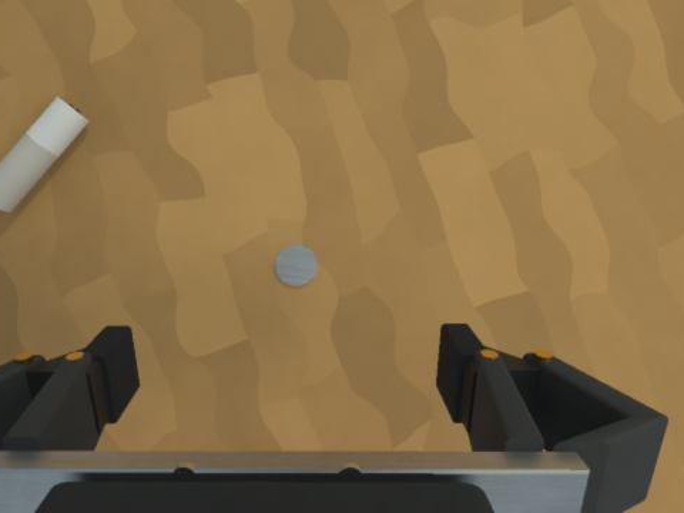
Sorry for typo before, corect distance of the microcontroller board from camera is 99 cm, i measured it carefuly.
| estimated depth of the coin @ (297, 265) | 24.1 cm |
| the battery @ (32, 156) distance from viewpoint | 20.9 cm |
